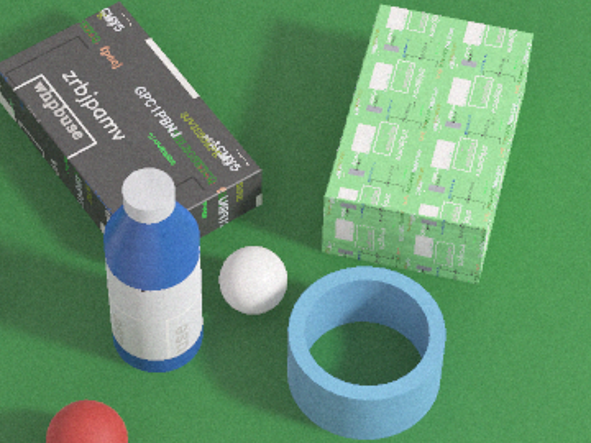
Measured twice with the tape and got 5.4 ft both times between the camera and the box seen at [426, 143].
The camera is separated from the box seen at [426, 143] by 5.4 ft.
